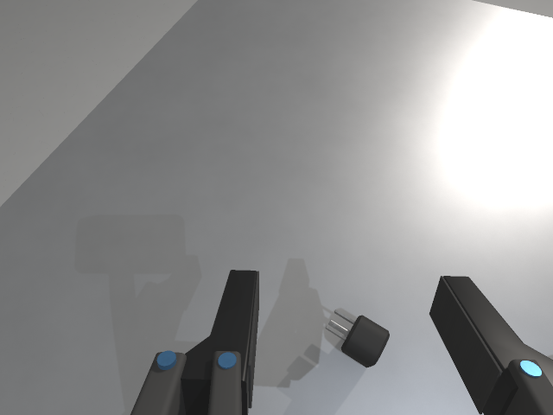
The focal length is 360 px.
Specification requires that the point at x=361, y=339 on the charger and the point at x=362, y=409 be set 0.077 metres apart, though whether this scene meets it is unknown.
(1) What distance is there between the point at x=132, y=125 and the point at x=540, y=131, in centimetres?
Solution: Approx. 40.4 centimeters
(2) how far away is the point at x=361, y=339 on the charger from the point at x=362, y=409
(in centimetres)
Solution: Approx. 5.6 centimeters
